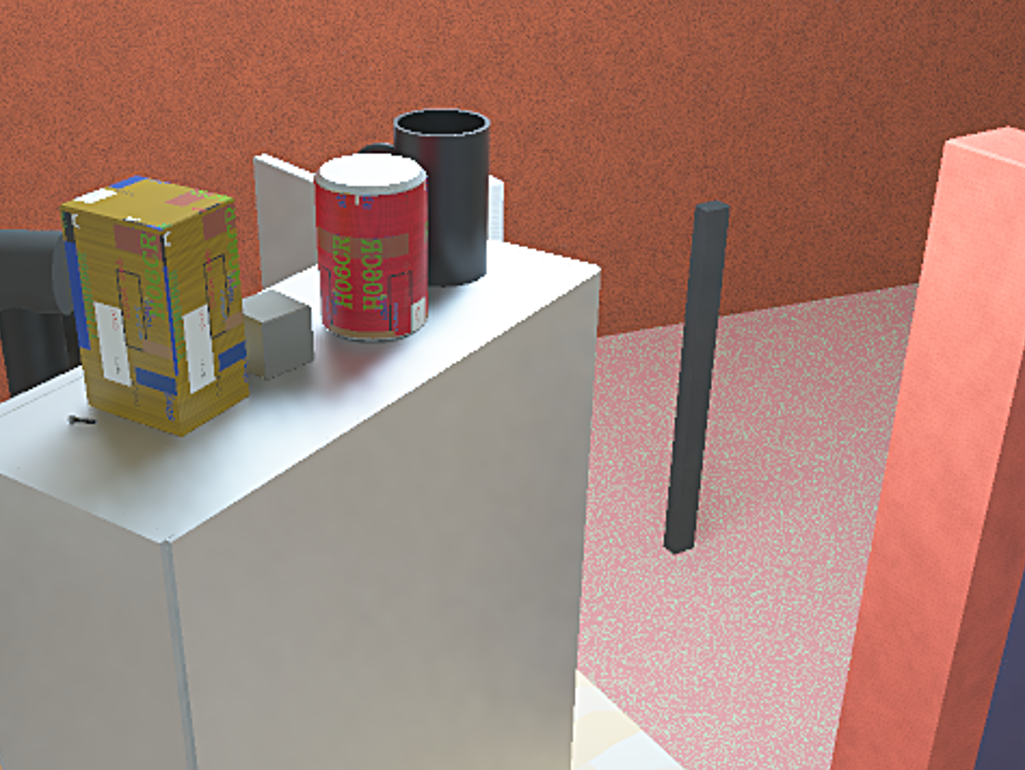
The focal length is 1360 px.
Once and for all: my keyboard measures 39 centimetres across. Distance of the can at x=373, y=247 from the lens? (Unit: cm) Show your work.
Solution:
Real size ≈ 12.4 cm
Opposite edges: (368, 154), (377, 342)
Apparent size = √((377 − 368)² + (342 − 154)²) = 188 px
Depth = focal length × real size / apparent size = 1360 × 12.4 / 188 = 89.7 cm
